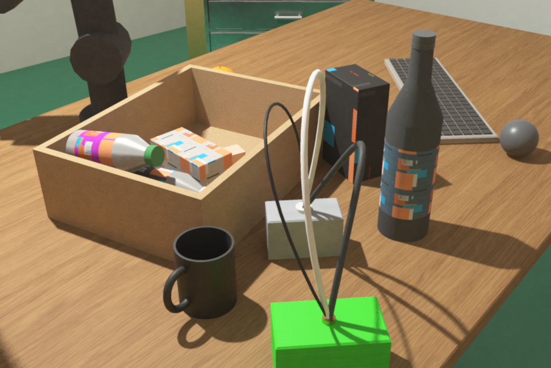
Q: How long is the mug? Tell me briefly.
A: The span of the mug along its longest direction is 0.116 m.
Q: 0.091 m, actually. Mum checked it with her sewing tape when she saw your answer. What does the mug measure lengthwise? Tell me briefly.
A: The overall length of the mug works out to 0.091 m.
